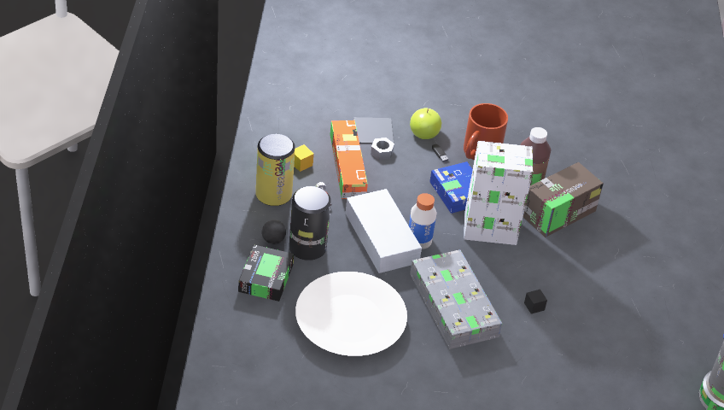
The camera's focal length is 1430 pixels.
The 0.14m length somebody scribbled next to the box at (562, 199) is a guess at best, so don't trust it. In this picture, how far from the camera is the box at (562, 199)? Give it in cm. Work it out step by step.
True size: about 15.0 cm
Edges: (524, 218), (598, 180)
Apparent size = sqrt((598 - 524)^2 + (218 - 180)^2) = 83 px
Depth = focal length * true size / apparent size = 1430 * 15.0 / 83 = 258.4 cm
